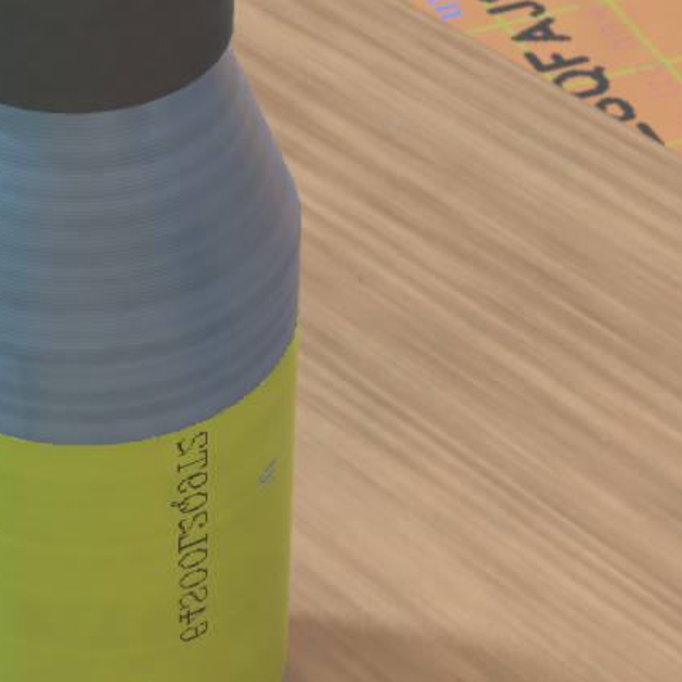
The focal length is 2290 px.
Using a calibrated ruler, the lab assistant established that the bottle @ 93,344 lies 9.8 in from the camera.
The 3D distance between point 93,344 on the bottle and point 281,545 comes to 2.2 in.
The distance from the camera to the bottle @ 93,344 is 9.8 in.
